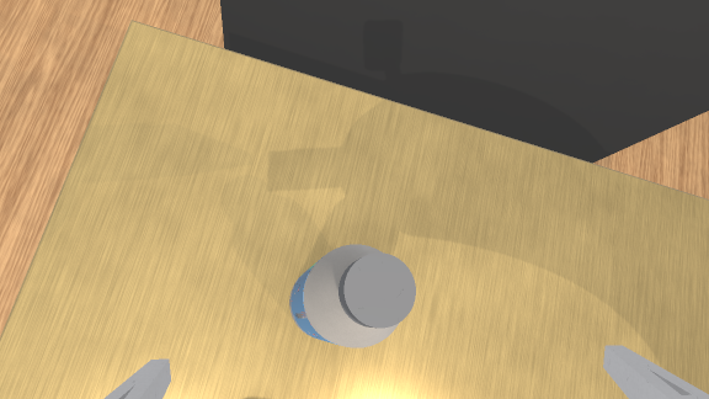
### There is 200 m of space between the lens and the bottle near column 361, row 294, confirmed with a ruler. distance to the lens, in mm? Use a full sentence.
It looks closer to 203 millimeters, so I'd double-check that 200 m.

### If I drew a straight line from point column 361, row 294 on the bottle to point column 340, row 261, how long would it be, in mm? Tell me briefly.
It's about 34 millimeters.

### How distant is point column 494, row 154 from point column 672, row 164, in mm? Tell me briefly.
My estimate is 1288 millimeters.

